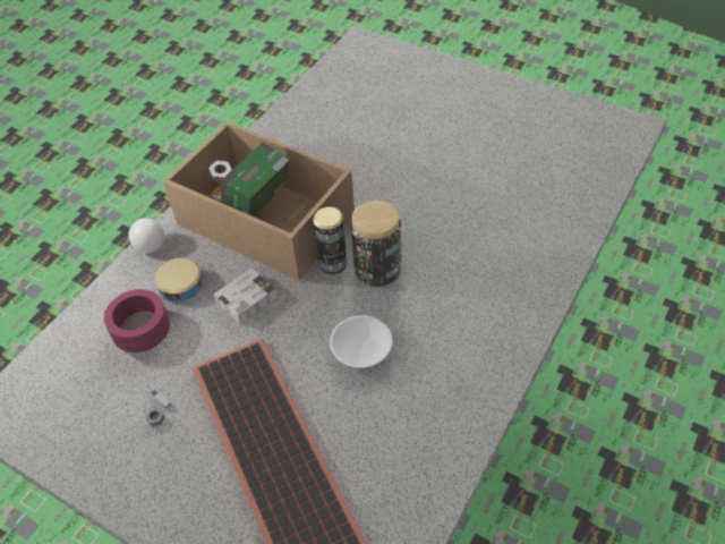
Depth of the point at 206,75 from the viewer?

3040mm or so.

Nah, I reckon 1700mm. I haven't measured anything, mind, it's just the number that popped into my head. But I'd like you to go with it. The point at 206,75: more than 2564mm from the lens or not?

yes

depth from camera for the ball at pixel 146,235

About 1452mm.

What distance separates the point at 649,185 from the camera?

About 2541mm.

